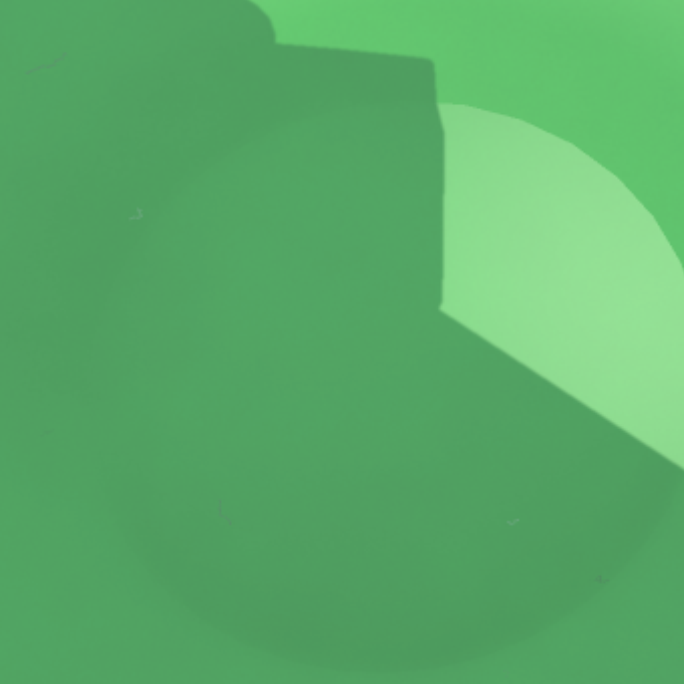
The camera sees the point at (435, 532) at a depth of 17.8 cm.
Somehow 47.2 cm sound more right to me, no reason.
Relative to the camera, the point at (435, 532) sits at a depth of 17.8 cm.
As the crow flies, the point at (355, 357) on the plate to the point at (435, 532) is 3.6 cm.
